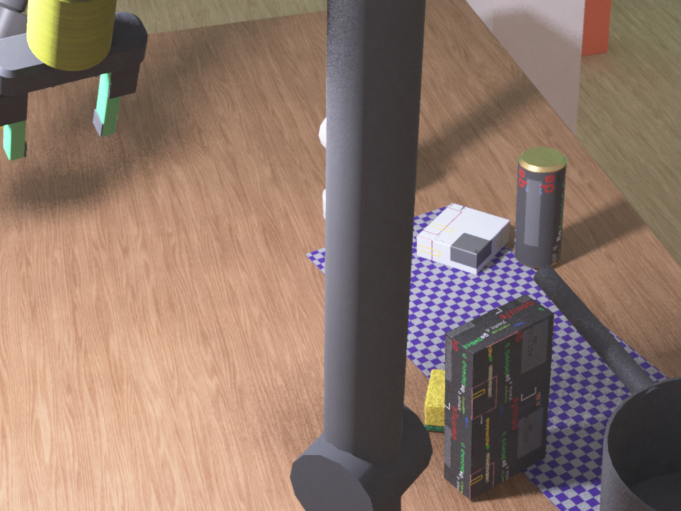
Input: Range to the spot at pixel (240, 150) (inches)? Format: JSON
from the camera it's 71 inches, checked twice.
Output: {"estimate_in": 71}
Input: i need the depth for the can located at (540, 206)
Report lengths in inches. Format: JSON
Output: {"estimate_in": 58.9}
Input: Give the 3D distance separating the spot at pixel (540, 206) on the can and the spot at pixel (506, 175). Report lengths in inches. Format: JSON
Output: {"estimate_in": 9.2}
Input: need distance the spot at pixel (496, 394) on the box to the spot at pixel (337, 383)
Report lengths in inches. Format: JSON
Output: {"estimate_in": 9.7}
